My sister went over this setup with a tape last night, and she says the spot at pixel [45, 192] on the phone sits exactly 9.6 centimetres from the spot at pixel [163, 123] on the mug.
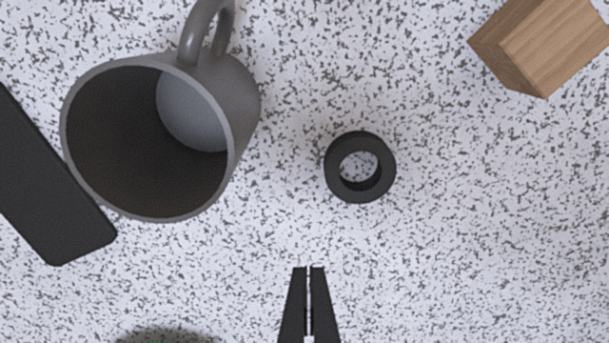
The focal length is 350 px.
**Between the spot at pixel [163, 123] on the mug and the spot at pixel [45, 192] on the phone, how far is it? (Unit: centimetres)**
9.6 cm

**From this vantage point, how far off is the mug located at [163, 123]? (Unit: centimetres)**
approximately 21.8 cm

